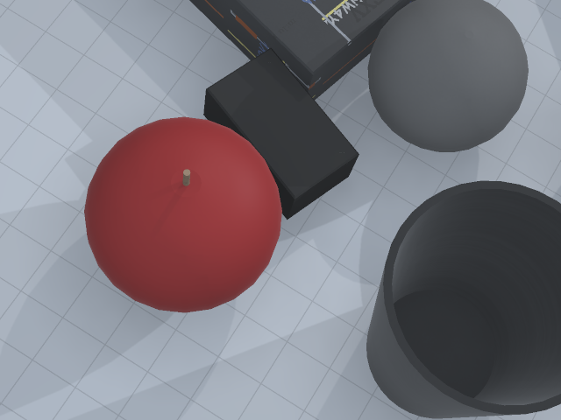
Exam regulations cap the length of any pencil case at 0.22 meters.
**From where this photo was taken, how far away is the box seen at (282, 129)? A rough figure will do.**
Estimated at 0.43 meters.

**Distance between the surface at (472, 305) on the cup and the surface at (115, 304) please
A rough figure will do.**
0.15 meters

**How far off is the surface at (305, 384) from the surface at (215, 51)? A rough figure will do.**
Approximately 0.16 meters.

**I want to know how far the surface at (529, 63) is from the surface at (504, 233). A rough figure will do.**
Estimated: 0.13 meters.

